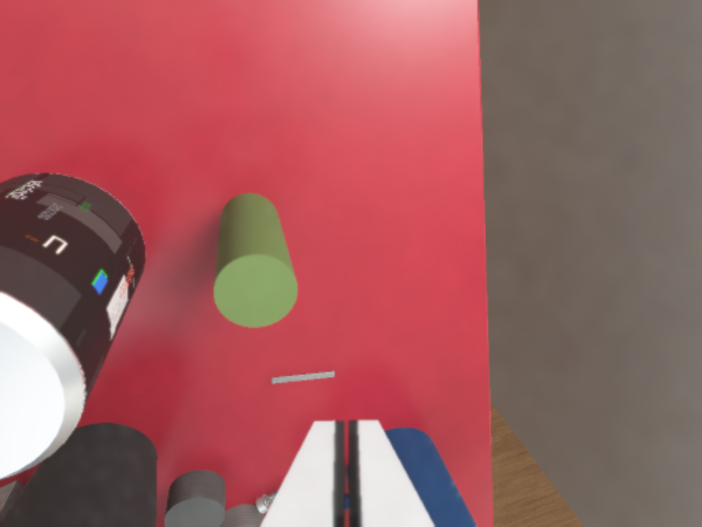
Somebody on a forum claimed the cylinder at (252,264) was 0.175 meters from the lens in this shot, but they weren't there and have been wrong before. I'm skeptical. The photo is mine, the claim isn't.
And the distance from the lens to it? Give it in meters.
0.153 m
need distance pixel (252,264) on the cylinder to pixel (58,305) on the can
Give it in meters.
0.059 m
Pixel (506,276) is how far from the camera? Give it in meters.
0.961 m
